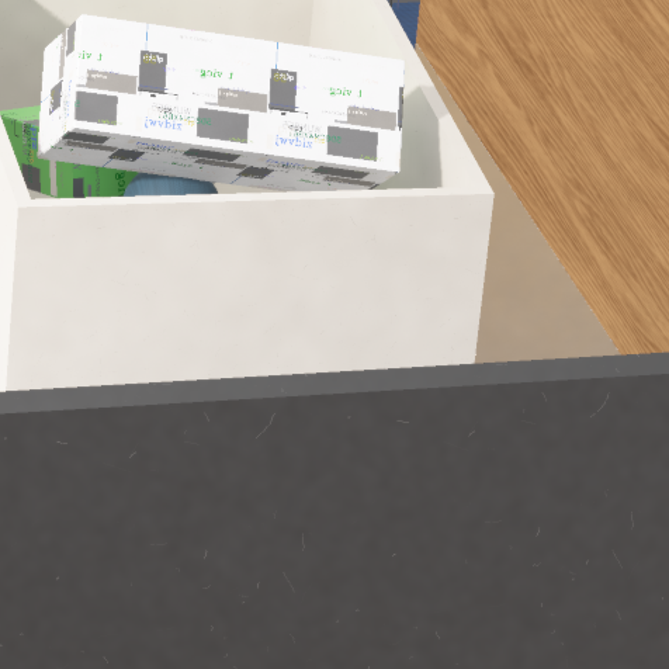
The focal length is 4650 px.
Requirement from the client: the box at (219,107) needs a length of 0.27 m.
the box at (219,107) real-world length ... 0.2 m
